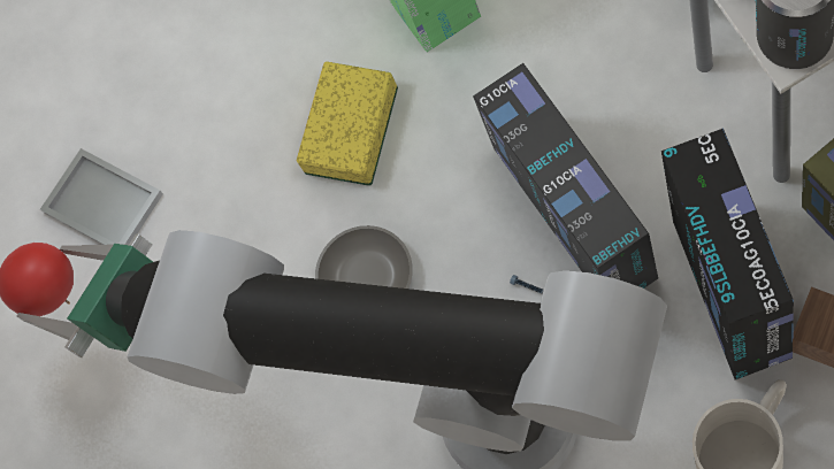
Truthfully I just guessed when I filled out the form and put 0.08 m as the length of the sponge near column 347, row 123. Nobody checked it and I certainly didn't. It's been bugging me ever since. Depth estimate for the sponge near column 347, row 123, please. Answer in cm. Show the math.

Real size ≈ 11.5 cm
Edge pixels: (332, 178), (361, 68)
Size in pixels = √((361 - 332)² + (178 - 68)²) = 114 px
Focal length ≈ 2040 px
Depth = focal length × real size / size in pixels = 2040 × 11.5 / 114 = 205.8 cm
